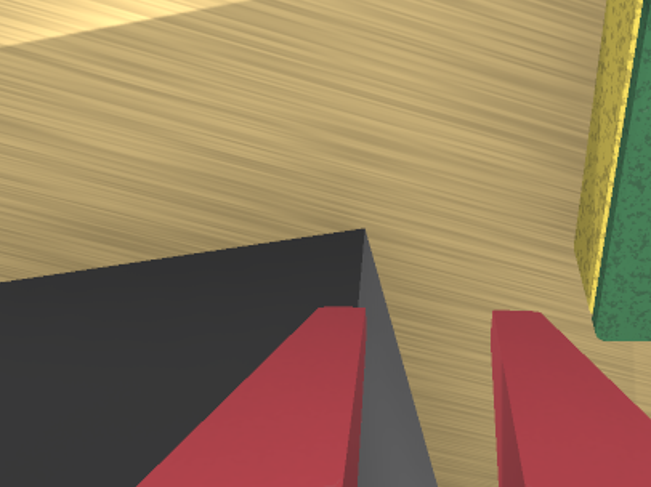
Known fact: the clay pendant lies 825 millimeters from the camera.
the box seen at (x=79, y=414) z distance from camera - 159 millimeters.
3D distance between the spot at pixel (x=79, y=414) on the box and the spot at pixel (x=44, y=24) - 76 millimeters.
